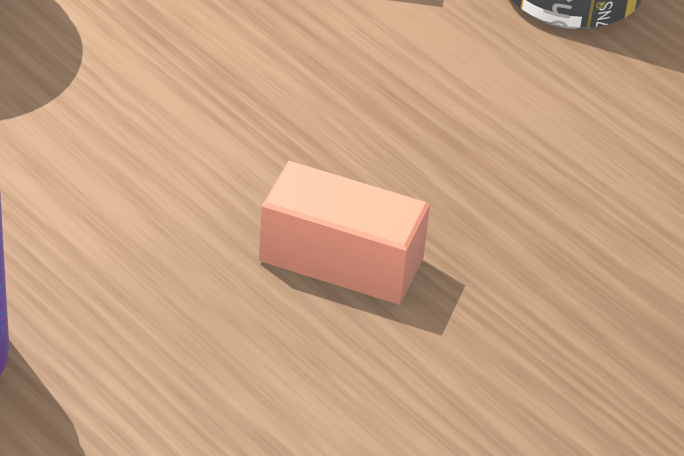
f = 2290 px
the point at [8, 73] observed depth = 92 centimeters.
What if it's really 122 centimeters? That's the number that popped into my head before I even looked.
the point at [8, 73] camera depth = 92 centimeters.
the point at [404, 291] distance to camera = 84 centimeters.
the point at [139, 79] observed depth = 92 centimeters.
